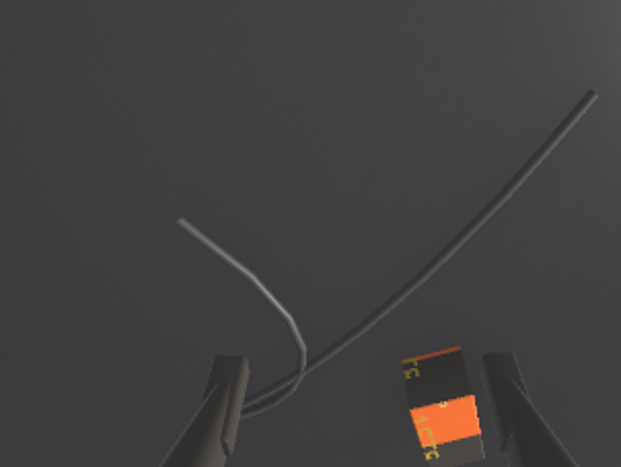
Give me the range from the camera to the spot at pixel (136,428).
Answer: It's 35.8 cm away.
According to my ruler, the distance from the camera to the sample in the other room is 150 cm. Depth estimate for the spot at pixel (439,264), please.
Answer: The camera is 26.6 cm from the spot at pixel (439,264).
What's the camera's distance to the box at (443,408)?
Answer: Estimated at 26.7 cm.
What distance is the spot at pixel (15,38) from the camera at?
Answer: The camera is 22.2 cm from the spot at pixel (15,38).
